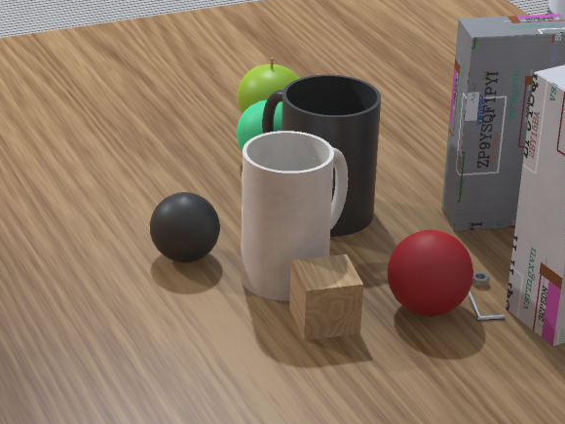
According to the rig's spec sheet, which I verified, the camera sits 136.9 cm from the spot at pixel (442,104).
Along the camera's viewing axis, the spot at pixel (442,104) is 136.9 cm out.
